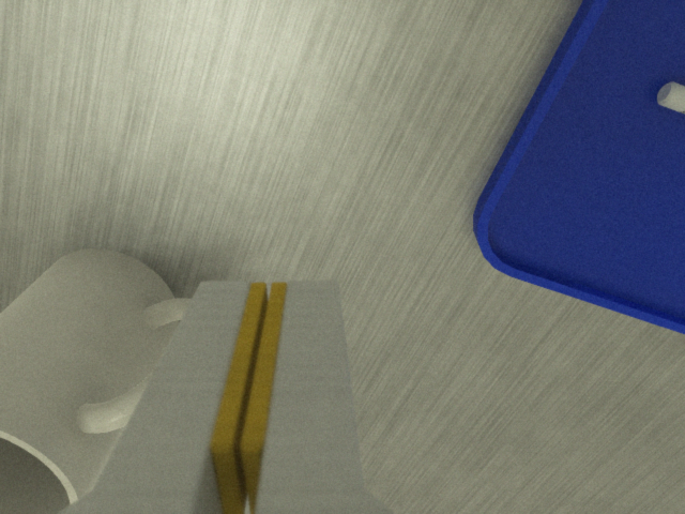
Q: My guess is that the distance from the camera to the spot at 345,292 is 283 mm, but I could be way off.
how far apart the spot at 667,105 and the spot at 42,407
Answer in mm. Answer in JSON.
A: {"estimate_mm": 245}
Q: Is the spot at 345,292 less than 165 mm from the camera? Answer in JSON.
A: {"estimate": false}
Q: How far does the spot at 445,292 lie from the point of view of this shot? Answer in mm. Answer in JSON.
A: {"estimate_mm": 243}
